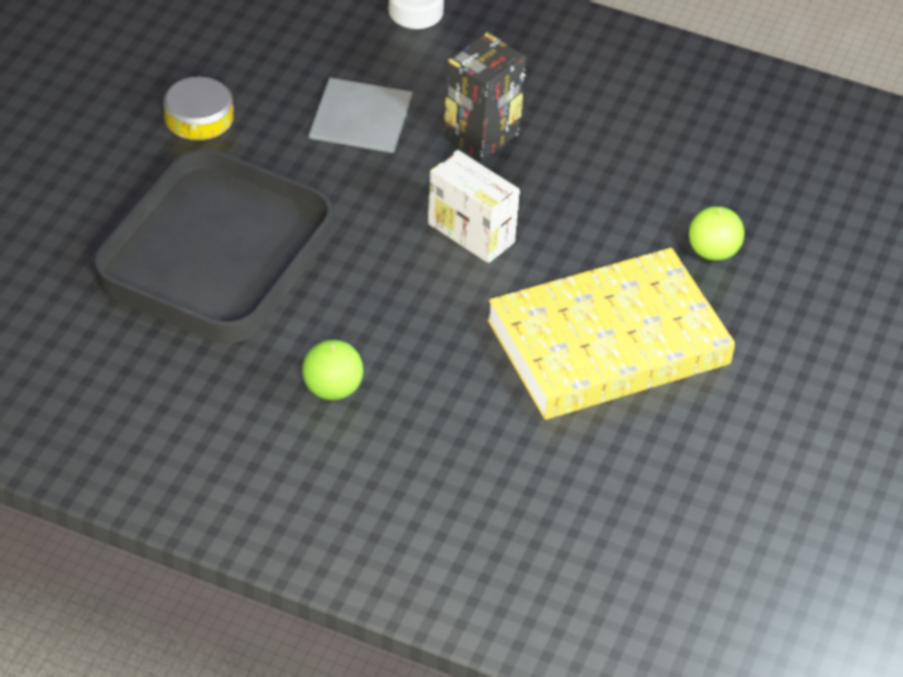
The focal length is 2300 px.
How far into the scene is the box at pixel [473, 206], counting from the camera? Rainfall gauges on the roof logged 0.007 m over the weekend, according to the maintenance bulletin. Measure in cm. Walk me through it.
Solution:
Real size ~ 11.8 cm
Edges: (431, 179), (514, 233)
Size in the image = sqrt((514 - 431)**2 + (233 - 179)**2) = 99 px
Distance = focal length * real size / size in the image = 2300 * 11.8 / 99 = 274.1 cm
